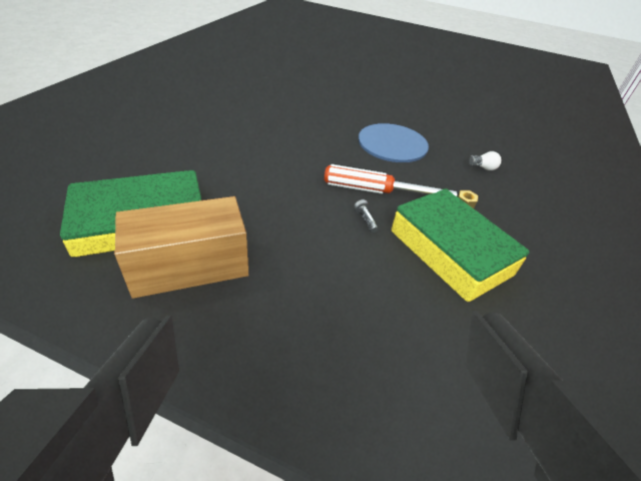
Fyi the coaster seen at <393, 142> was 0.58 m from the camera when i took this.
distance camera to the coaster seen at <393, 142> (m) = 0.58
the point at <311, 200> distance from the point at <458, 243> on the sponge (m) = 0.18
